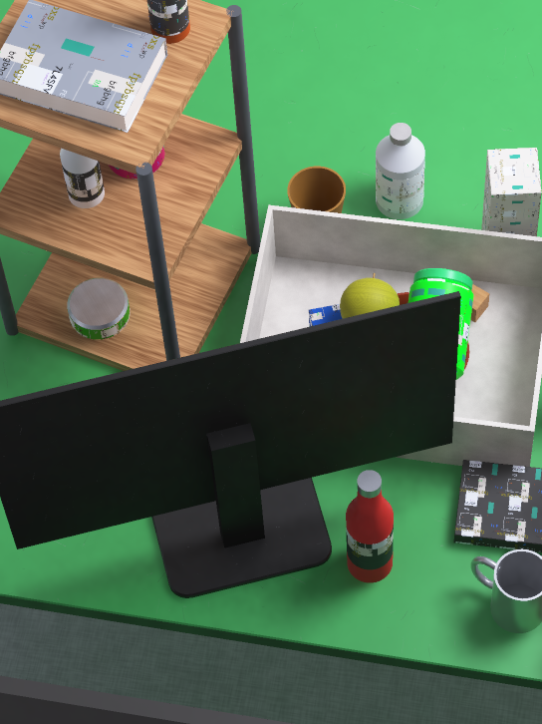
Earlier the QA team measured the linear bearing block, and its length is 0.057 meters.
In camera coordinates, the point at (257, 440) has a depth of 2.8 meters.
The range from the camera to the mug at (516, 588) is 2.9 meters.
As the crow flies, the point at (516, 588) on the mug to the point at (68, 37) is 0.9 meters.
